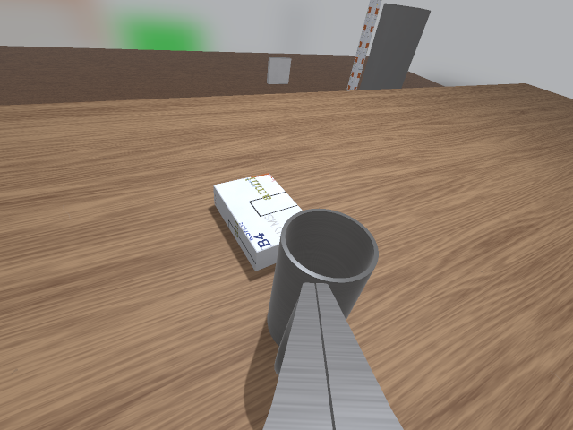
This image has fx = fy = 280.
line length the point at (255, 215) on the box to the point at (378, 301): 0.16 m
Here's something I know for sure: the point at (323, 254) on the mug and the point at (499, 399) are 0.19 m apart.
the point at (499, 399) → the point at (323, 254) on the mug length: 0.19 m
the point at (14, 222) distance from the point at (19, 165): 0.126 m
